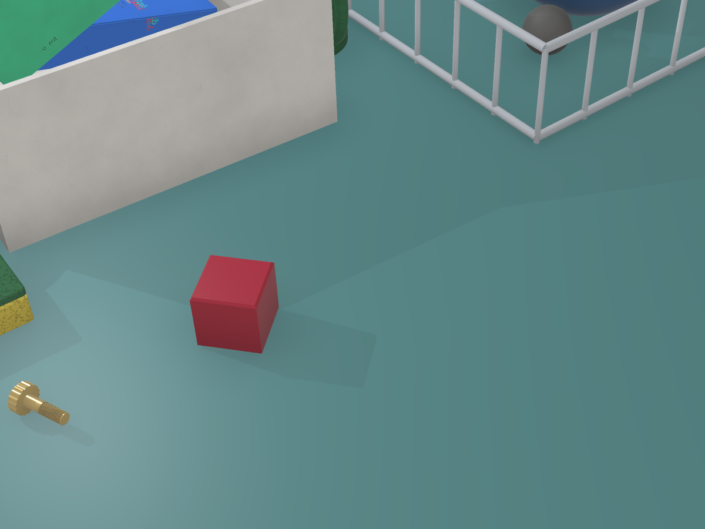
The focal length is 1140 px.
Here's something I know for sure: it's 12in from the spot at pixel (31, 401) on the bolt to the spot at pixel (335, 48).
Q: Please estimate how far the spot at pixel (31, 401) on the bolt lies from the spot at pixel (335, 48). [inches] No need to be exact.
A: 12in.
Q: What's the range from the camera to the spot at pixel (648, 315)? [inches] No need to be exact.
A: 20in.
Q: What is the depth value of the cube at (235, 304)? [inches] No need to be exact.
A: 19in.
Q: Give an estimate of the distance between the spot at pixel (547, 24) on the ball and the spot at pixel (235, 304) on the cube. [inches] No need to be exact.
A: 11in.
